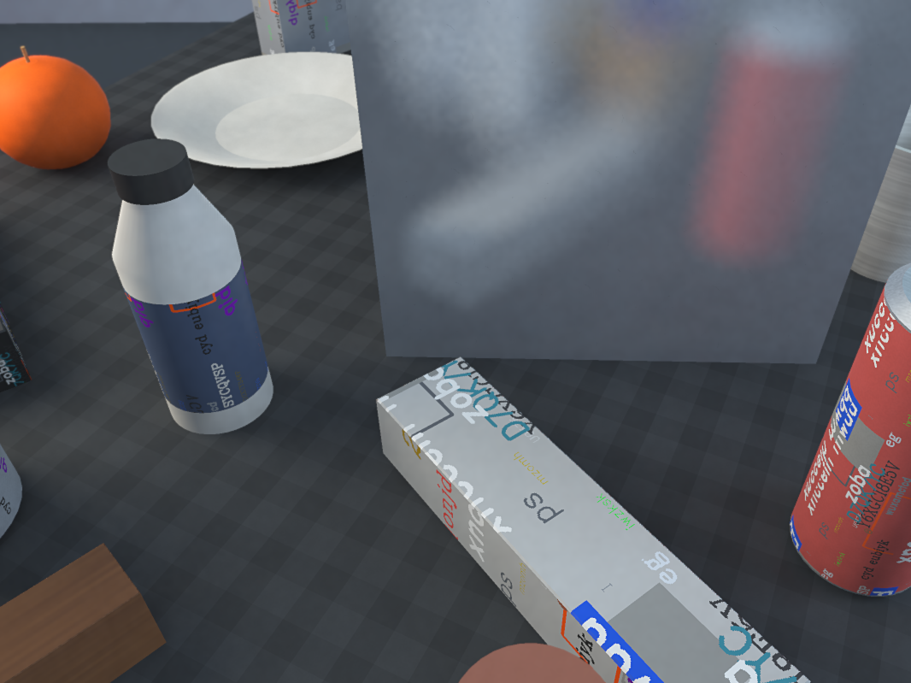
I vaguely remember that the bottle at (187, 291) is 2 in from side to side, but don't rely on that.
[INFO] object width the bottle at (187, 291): 1.9 in
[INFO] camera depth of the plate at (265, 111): 25.3 in
